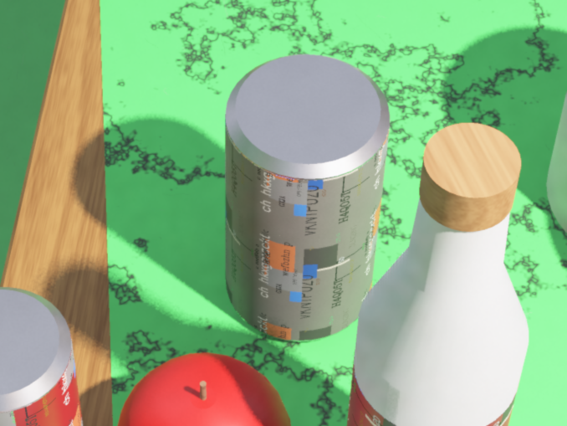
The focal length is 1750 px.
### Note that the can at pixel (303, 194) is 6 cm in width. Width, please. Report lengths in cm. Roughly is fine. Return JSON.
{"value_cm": 6}

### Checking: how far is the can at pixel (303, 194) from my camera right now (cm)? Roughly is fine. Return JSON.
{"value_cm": 64}

